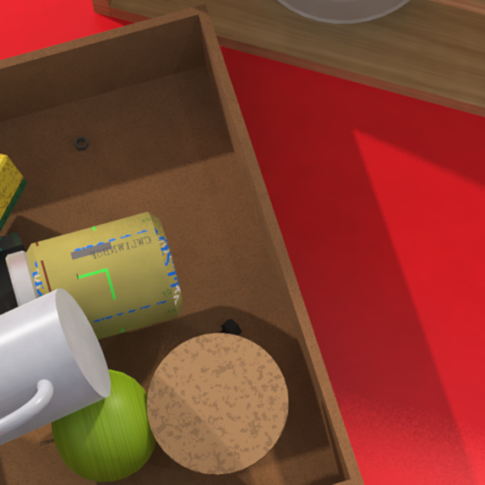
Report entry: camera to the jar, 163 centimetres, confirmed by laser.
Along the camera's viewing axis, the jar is 163 centimetres out.
